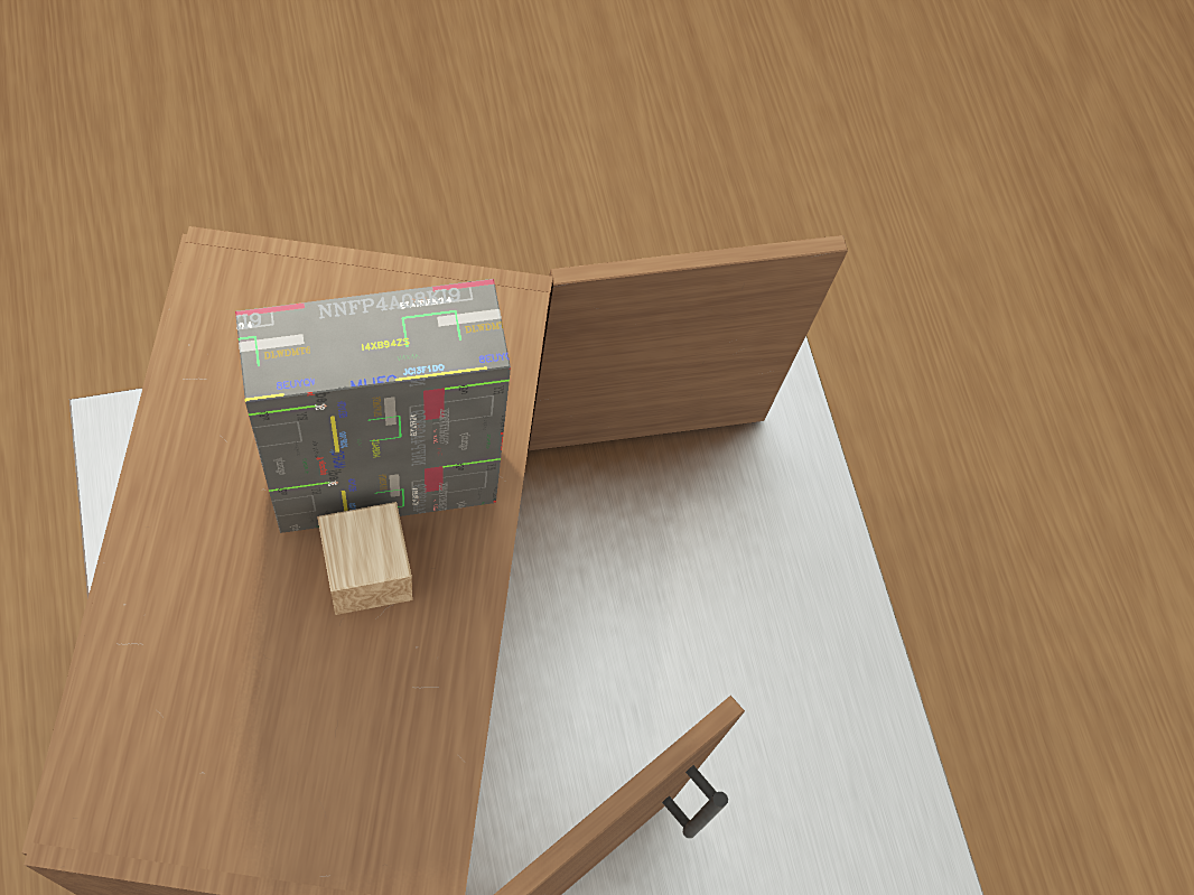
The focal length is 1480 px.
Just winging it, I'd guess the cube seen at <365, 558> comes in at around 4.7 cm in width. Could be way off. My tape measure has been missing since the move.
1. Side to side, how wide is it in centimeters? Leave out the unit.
5.2
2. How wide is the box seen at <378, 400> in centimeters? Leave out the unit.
14.9
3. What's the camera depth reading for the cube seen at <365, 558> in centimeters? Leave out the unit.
95.3
